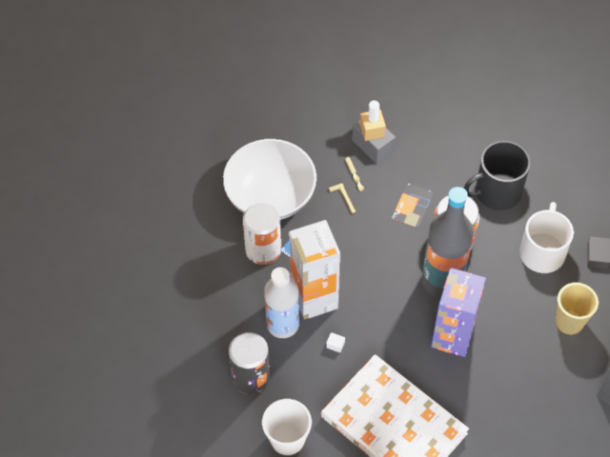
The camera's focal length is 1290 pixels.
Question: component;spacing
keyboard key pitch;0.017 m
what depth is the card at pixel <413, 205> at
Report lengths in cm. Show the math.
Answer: Physical size ≈ 5.1 cm
Edge pixels: (400, 200), (425, 210)
Size in the image = √((425 − 400)² + (210 − 200)²) = 27 px
Distance from the camera = focal length × physical size / size in the image = 1290 × 5.1 / 27 = 243.7 cm
